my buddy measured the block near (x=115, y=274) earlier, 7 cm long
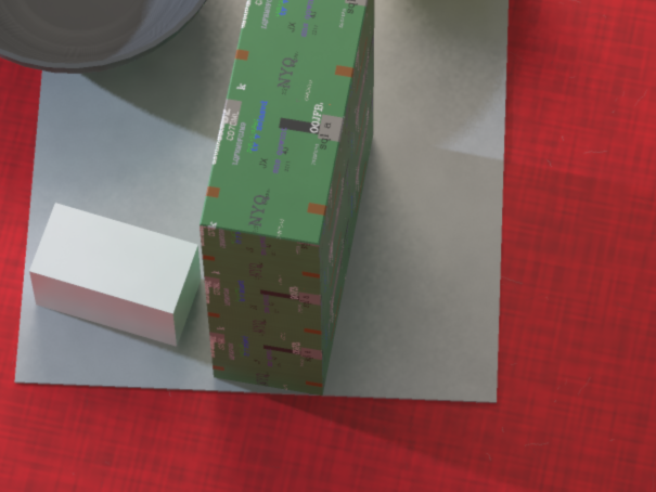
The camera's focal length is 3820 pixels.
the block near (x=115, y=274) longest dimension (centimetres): 7
